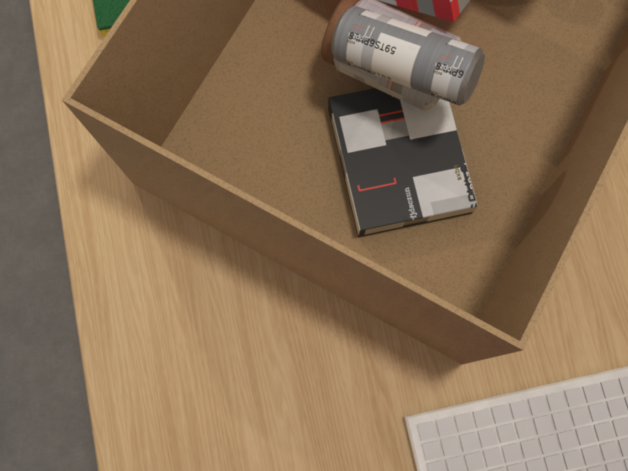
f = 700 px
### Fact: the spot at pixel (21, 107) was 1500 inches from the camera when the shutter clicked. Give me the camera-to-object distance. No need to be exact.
I think there's been a mix-up: it looks like 66 inches, not 1500 inches.

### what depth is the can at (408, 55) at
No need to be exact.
about 24 inches

